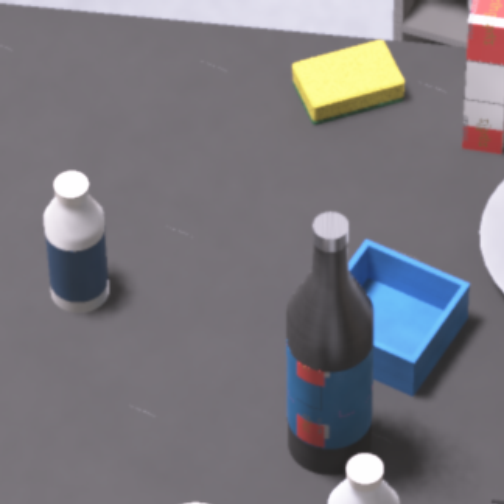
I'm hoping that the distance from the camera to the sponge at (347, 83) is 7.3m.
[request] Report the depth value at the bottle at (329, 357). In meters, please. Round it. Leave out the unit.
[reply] 3
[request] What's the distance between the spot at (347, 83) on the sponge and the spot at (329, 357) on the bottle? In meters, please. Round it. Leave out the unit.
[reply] 0.5
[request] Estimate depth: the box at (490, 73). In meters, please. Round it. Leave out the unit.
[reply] 3.3
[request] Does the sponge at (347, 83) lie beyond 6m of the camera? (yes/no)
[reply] no
